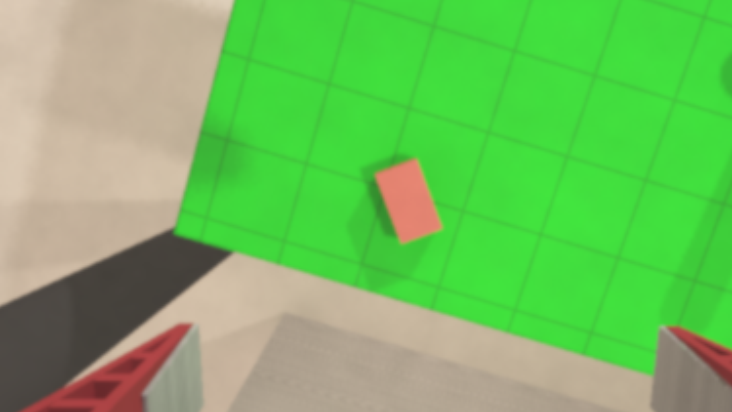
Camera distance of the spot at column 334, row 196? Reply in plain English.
Maybe 0.314 meters.

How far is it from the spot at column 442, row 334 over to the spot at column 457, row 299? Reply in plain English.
Around 0.993 meters.

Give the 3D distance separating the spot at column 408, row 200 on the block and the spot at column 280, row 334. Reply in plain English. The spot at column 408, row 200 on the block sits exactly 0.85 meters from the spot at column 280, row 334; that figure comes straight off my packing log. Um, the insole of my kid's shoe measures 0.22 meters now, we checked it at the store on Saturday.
0.85 meters

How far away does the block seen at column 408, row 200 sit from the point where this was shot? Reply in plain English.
That's 0.277 meters.

